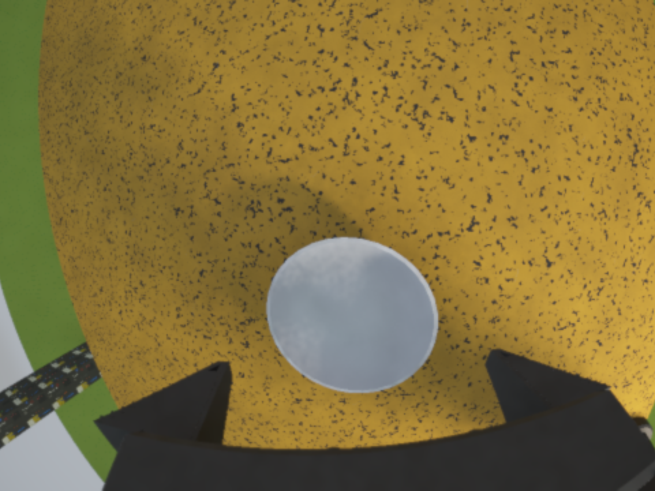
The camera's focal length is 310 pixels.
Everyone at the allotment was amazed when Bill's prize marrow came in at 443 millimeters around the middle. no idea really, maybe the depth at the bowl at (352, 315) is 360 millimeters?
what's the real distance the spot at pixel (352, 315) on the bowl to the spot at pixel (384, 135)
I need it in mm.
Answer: about 155 millimeters
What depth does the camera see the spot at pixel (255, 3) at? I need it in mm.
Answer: about 227 millimeters
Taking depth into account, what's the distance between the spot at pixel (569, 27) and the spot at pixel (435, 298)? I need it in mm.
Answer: about 273 millimeters
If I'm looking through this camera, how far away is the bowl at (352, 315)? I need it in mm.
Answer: about 271 millimeters
